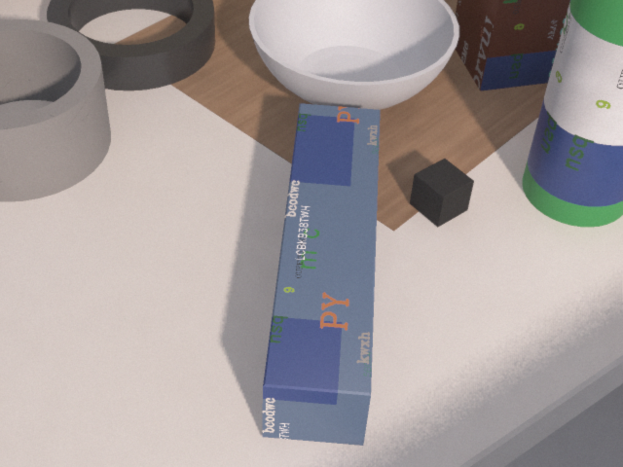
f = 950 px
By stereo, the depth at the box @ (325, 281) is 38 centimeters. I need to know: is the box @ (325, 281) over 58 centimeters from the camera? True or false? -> false
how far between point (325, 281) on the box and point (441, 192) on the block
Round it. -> about 9 centimeters
